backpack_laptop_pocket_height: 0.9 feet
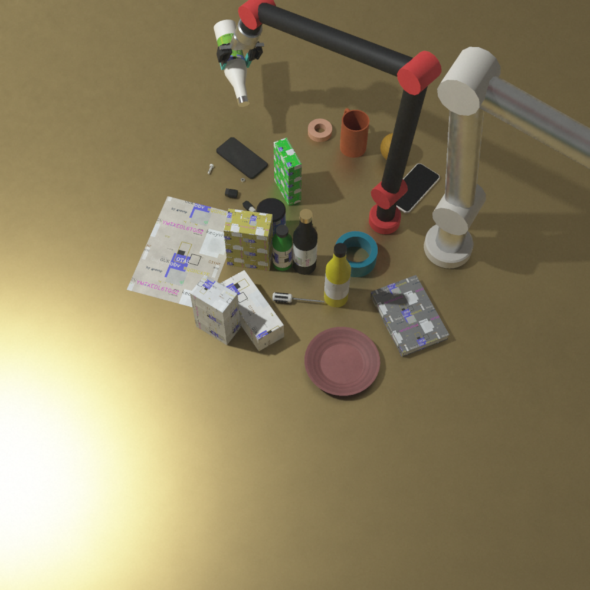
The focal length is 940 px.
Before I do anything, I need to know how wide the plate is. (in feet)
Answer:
Roughly 0.6 feet.
